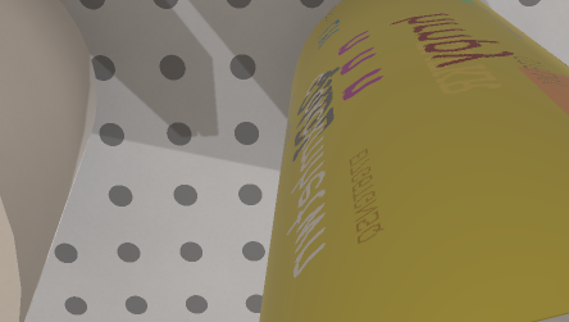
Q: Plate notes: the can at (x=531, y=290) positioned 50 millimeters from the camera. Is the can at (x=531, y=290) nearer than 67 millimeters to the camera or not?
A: Yep.
